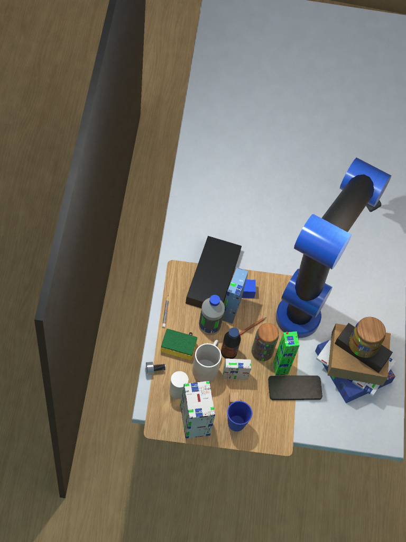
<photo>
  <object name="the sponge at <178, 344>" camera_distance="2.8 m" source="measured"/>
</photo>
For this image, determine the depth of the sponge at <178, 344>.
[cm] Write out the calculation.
Depth ~ 280.0 cm (your figure)
There's nothing to calculate: the depth is 280.0 cm.
